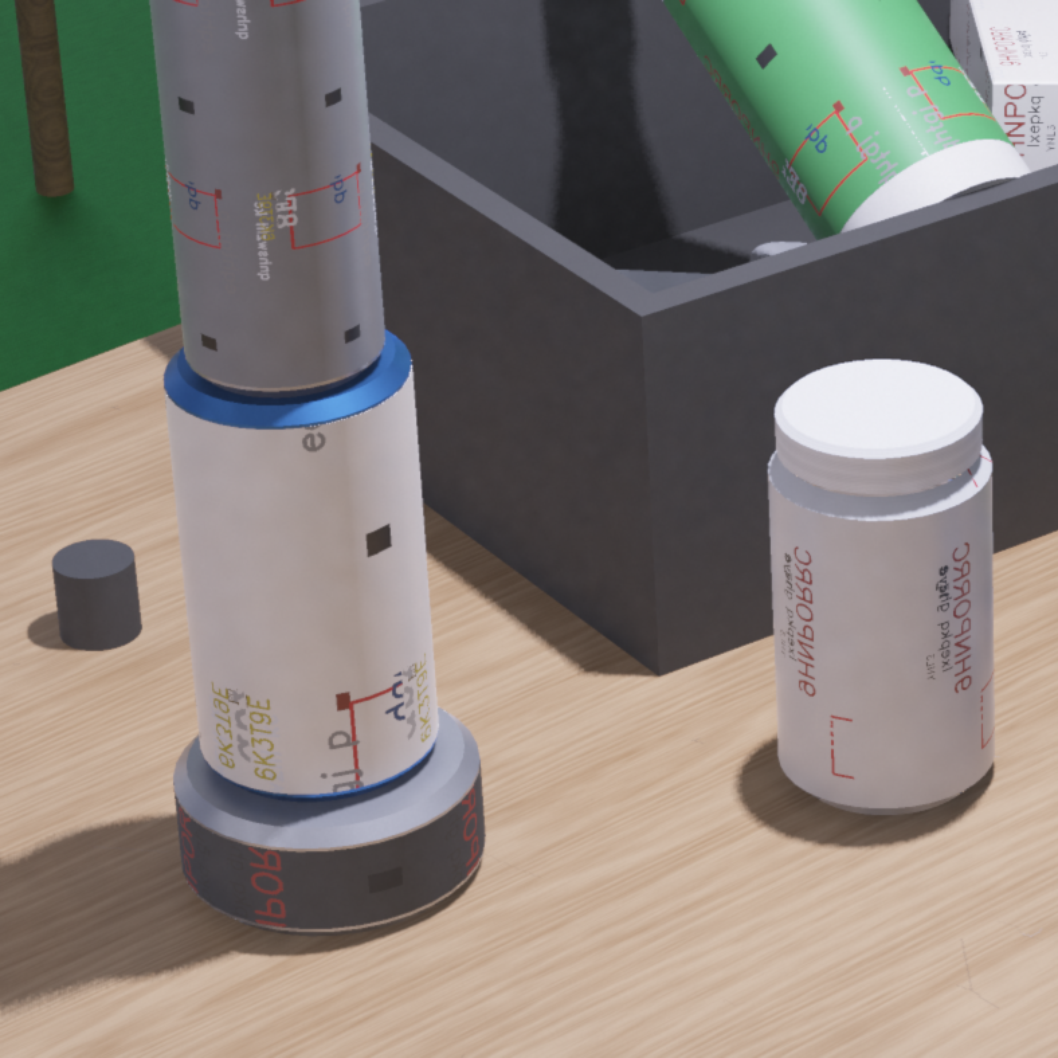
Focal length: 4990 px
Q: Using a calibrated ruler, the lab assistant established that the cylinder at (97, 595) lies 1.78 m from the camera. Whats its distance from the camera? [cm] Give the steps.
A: Distance from the camera = 178.0 cm (your figure)
No estimate is needed, so the answer is 178.0 cm.
